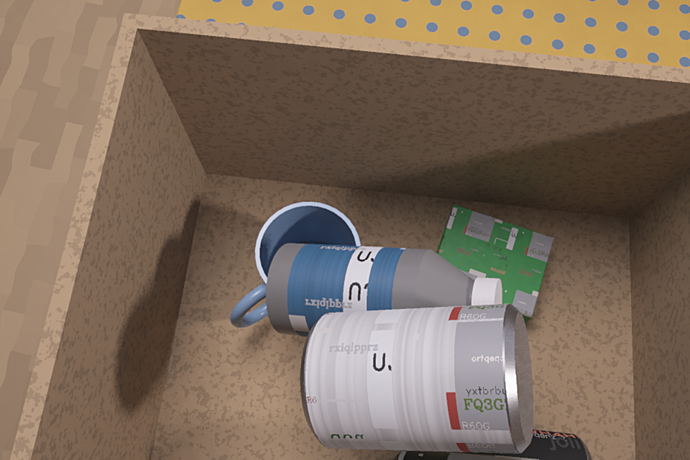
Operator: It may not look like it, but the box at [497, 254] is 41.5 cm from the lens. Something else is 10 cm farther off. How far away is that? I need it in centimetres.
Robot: 51.5
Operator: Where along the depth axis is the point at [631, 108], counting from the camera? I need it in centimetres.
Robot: 31.8
